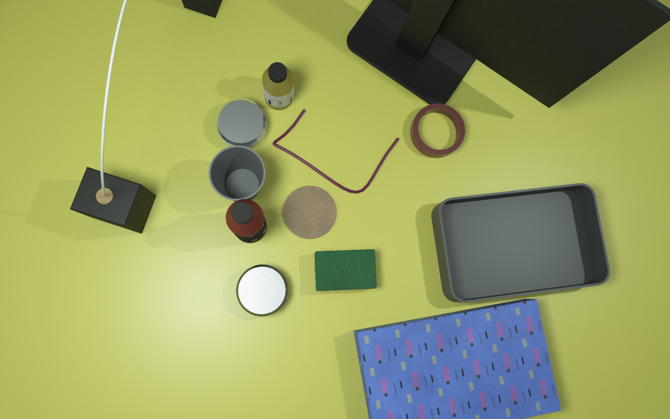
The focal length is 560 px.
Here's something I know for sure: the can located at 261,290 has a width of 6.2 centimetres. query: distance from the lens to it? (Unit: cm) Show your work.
Actual span = 6.2 cm (given)
Endpoints: (236, 290), (287, 290)
Span in the image = 287 − 236 = 51 px
Distance from the camera = focal length × actual span / span in the image = 560 × 6.2 / 51 = 68.1 cm
